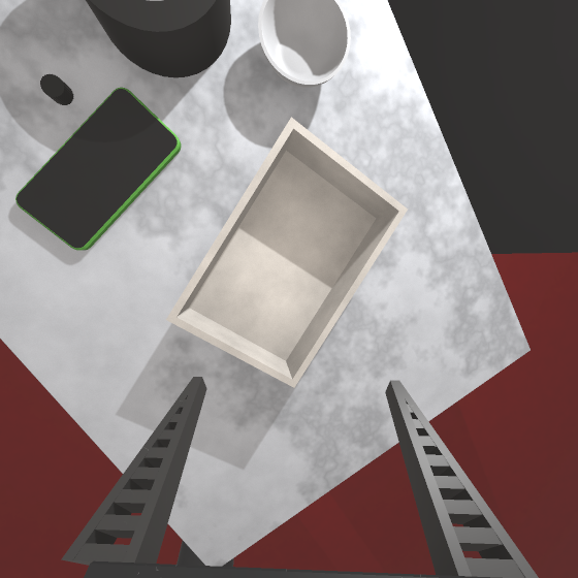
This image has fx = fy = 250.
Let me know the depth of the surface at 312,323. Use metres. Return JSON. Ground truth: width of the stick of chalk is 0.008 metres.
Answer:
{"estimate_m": 0.272}
